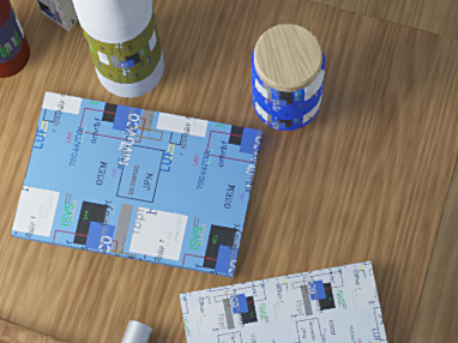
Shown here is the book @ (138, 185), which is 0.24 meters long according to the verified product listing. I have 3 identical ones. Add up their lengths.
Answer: 0.72 meters.
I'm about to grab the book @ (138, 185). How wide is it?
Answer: Approximately 0.17 meters.
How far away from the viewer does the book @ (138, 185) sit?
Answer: Approximately 1.41 meters.
